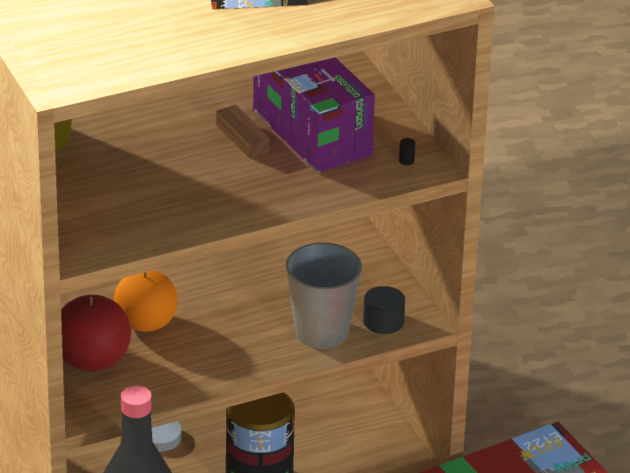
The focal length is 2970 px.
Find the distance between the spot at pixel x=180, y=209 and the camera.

approx. 2.98 meters

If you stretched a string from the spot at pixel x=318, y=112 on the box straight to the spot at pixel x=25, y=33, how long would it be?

approx. 0.32 meters

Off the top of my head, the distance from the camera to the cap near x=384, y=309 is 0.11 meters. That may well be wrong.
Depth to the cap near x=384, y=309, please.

approx. 3.14 meters

